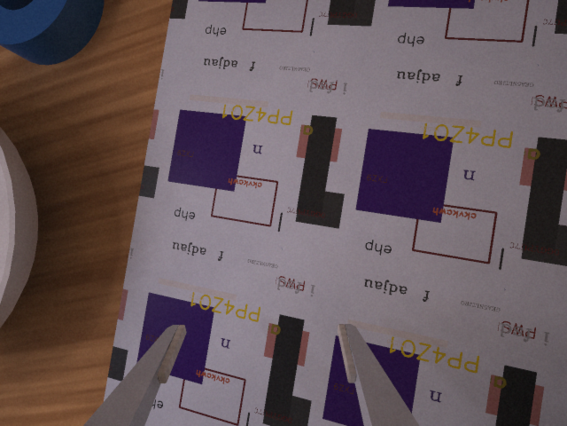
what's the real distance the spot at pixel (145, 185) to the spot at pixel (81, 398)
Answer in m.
0.119m

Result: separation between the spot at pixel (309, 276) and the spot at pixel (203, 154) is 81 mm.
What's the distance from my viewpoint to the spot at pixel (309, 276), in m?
0.132m

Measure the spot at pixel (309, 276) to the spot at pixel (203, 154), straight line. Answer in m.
0.081m

